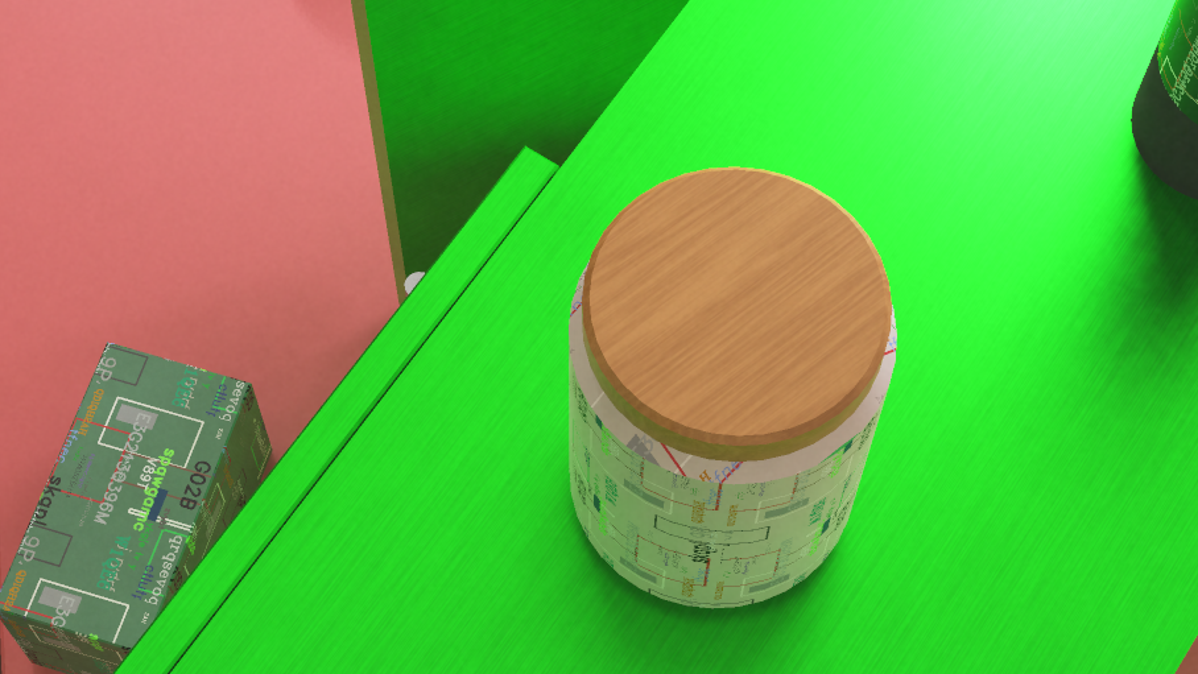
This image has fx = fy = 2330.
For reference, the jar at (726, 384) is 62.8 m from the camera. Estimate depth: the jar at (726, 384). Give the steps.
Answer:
62.8 m can't be right, so I'll go by the picture.
Real size ≈ 8.6 cm
Edges: (569, 387), (888, 387)
Size in pixels = 888 − 569 = 319 px
Depth = focal length × real size / size in pixels = 2330 × 8.6 / 319 = 62.8 cm
